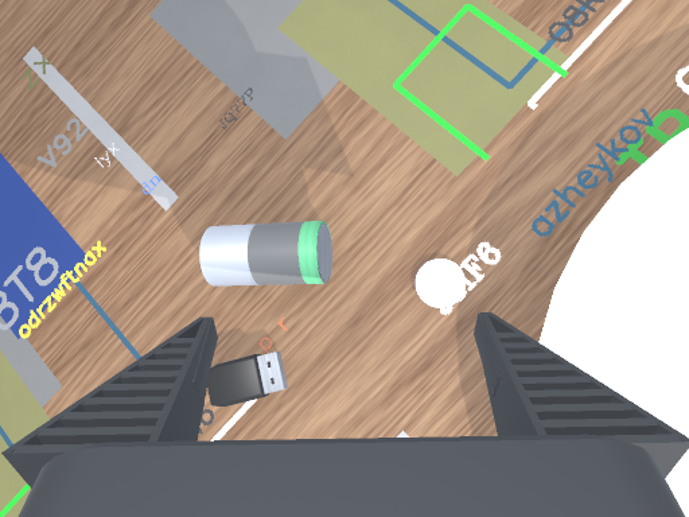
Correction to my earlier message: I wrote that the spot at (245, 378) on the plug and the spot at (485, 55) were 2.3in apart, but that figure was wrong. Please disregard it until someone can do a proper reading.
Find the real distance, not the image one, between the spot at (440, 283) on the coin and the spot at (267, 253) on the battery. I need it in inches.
2.8in.
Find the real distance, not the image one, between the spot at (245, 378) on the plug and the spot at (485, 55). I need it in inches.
6.8in.
